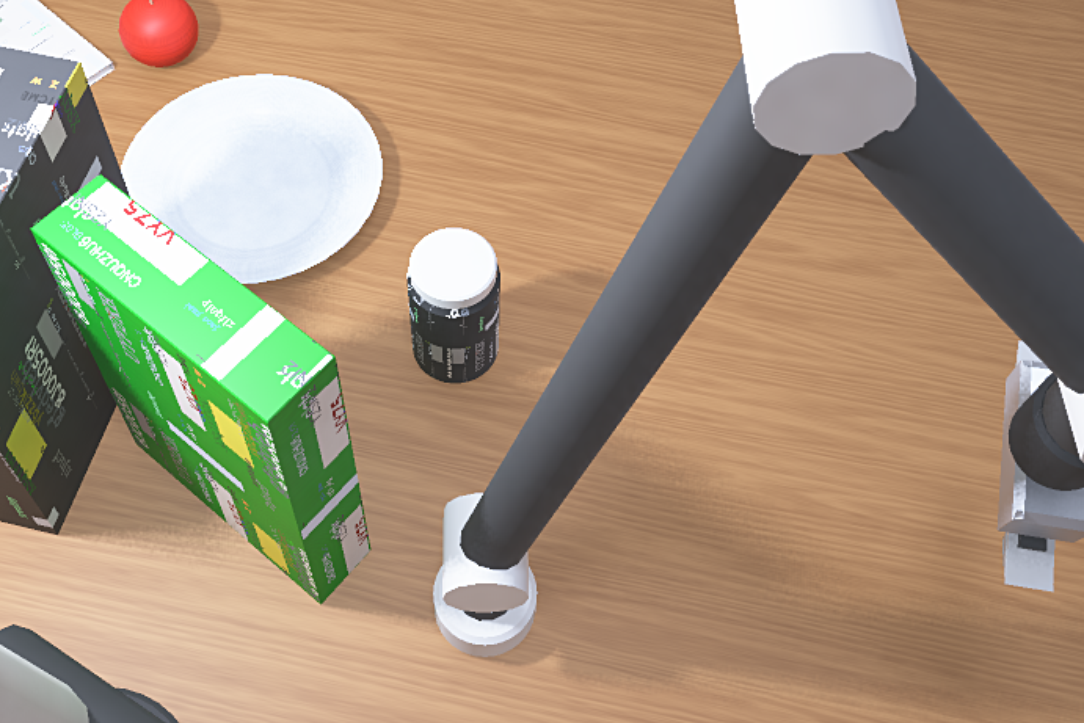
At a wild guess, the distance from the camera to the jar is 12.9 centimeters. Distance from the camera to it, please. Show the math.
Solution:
Actual size: about 6.5 cm
Opposite edges: (410, 305), (499, 305)
Size in pixels = 499 - 410 = 89 px
Focal length: about 1320 px
Depth = focal length * actual size / size in pixels = 1320 * 6.5 / 89 = 96.4 cm
